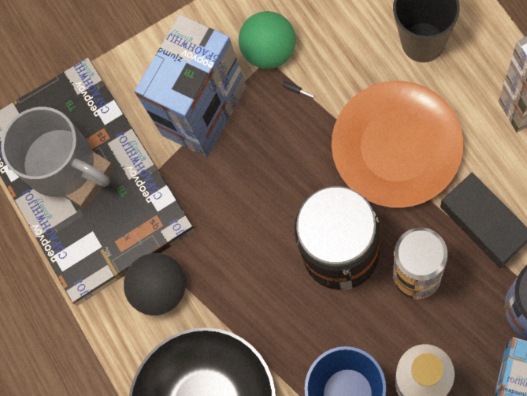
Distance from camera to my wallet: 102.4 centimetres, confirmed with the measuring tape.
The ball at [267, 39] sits 130.3 centimetres from the camera.
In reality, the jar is 8.3 centimetres wide.
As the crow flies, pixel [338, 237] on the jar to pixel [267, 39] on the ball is 27 centimetres.
